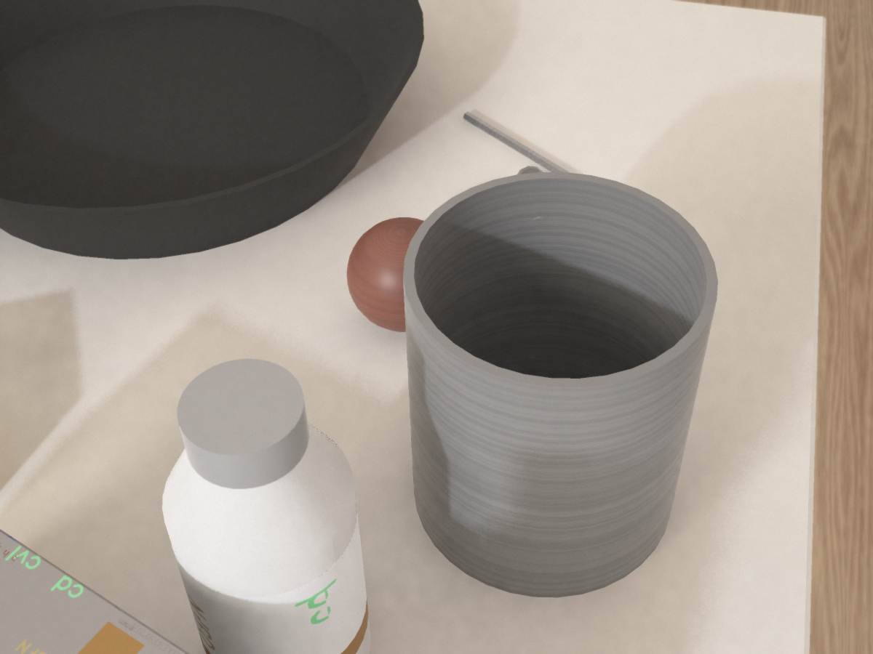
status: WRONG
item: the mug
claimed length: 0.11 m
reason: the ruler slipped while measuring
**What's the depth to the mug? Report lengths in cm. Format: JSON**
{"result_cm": 39.8}

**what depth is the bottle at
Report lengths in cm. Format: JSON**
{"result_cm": 28.5}

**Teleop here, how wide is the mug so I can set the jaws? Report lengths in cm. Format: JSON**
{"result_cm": 8.3}

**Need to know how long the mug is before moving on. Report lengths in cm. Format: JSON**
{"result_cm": 13.1}

